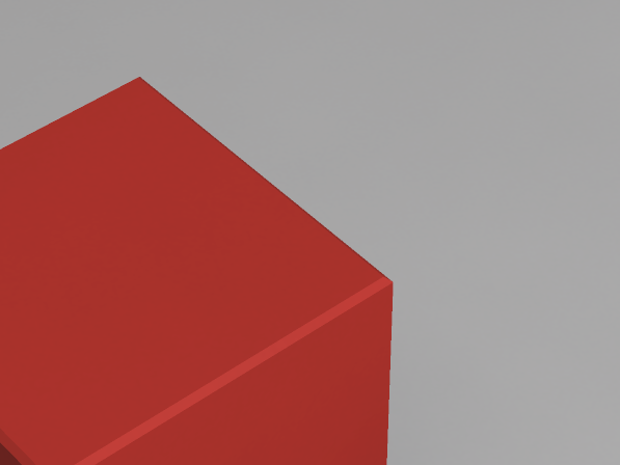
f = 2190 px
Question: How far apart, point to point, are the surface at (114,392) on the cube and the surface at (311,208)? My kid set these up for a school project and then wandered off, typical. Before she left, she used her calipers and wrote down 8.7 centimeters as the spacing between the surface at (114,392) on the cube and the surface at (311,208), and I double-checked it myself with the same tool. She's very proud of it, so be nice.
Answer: 8.7 centimeters

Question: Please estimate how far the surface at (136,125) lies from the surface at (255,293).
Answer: 3 centimeters

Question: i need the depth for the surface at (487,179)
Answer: 30.1 centimeters

